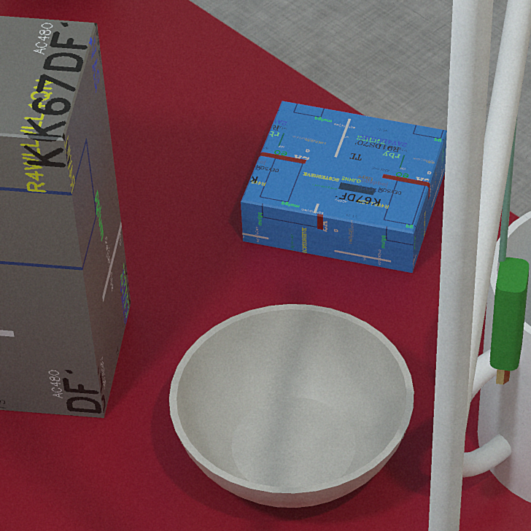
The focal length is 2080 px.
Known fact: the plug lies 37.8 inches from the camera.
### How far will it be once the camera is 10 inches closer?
27.8 inches

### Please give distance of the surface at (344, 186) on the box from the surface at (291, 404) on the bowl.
6.1 inches

